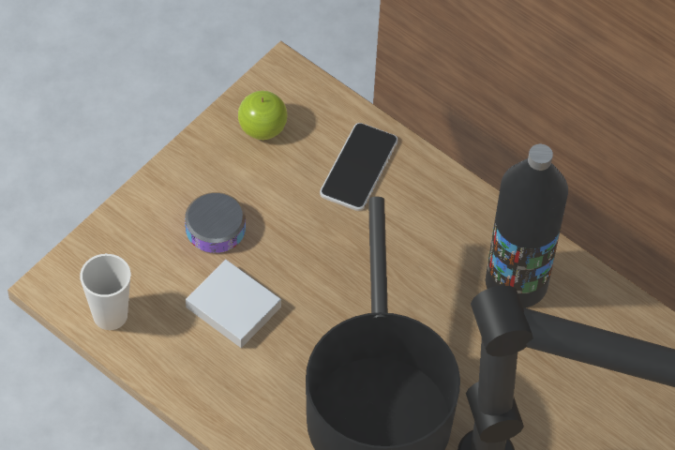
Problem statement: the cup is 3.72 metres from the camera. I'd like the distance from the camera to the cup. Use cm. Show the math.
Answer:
Distance from the camera = 372.0 cm (as stated)
Answer: 372.0 cm
